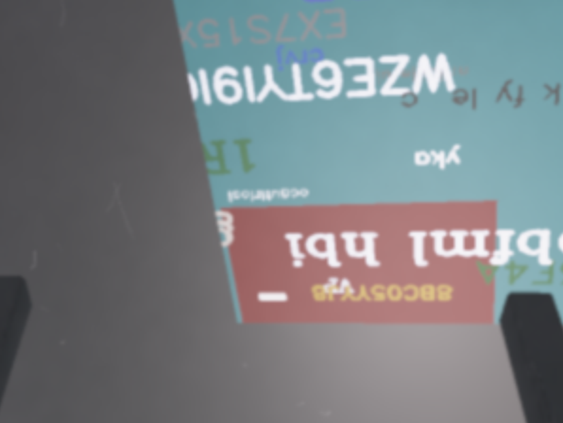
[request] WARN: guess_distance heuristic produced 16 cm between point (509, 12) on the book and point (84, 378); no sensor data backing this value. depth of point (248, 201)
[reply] 19 cm
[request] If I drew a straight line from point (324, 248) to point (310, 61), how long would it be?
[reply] 5 cm
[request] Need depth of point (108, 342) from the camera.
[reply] 26 cm
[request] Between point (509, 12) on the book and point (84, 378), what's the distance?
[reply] 18 cm
